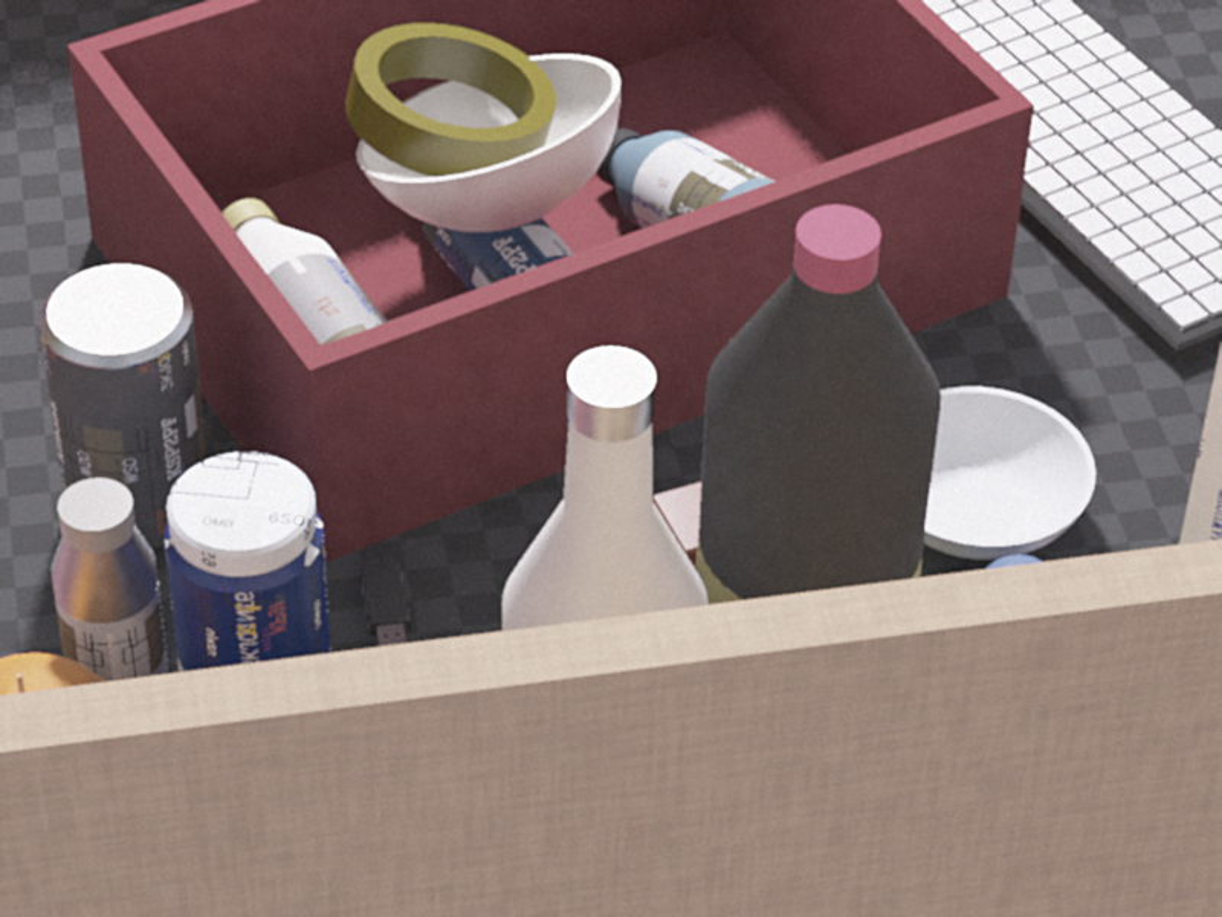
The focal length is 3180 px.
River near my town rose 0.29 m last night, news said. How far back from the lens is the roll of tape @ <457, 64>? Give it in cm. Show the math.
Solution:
True span ≈ 9.5 cm
Endpoints: (352, 78), (549, 128)
Span in the image = √((549 - 352)² + (128 - 78)²) = 203 px
Depth = focal length × true span / span in the image = 3180 × 9.5 / 203 = 148.8 cm
